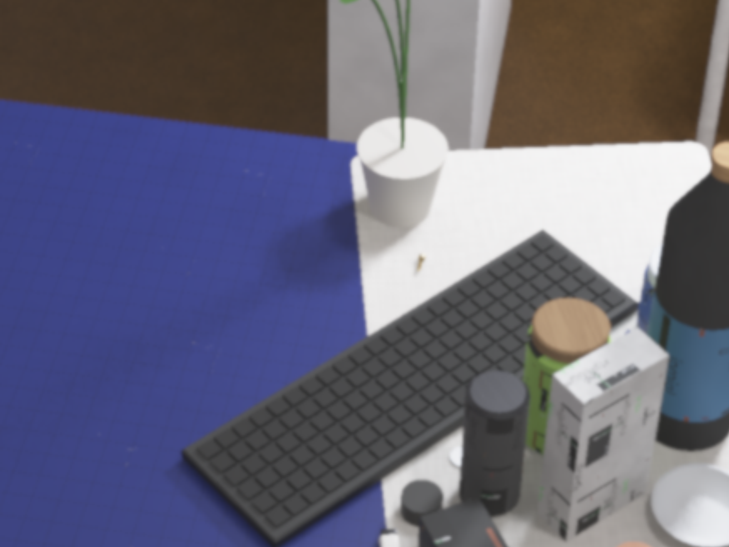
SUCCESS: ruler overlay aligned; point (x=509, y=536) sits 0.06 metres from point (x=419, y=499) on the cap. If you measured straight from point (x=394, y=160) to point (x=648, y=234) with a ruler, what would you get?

Around 0.19 metres

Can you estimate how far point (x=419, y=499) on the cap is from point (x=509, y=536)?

0.06 metres

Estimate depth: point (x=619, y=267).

Around 1.47 metres

